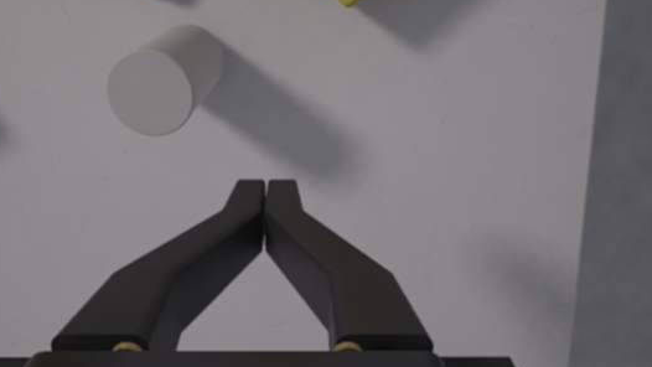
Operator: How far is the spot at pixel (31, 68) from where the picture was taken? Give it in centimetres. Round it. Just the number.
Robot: 23
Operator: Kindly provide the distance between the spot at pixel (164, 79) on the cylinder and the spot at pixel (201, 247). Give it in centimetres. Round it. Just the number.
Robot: 8
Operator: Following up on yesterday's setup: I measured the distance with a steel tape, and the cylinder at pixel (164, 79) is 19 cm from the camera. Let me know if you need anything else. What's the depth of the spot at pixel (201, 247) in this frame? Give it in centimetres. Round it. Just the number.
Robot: 13
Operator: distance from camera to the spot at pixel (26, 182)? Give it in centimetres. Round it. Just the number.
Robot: 28
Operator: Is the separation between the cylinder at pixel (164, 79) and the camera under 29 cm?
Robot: Yes.
